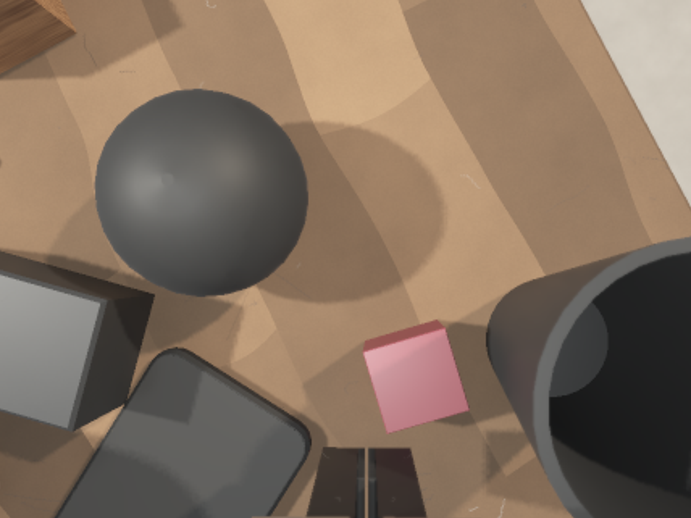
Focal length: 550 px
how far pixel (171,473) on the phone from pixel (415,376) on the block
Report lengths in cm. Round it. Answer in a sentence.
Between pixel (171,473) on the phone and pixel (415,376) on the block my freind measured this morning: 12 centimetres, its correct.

The segment joining pixel (171,473) on the phone and pixel (415,376) on the block has a length of 12 centimetres.

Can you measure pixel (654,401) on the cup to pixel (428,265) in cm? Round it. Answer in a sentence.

The vector from pixel (654,401) on the cup to pixel (428,265) has a length of 10 centimetres.

